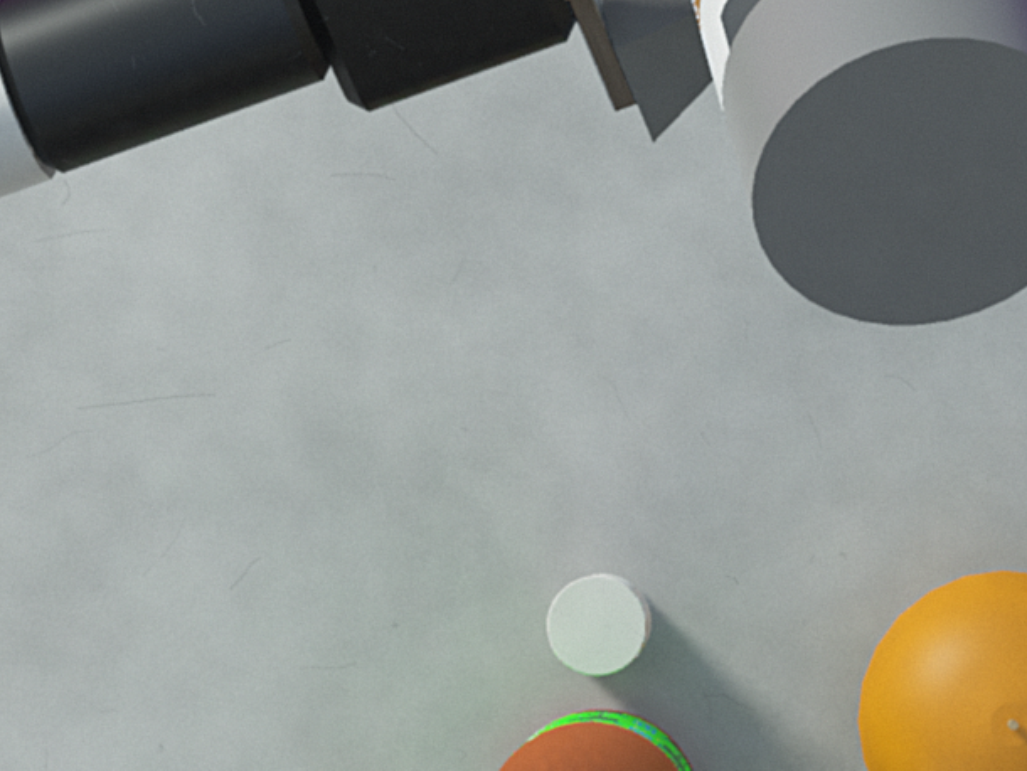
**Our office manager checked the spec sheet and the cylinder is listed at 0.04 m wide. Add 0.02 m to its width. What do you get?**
That comes to 0.06 m.

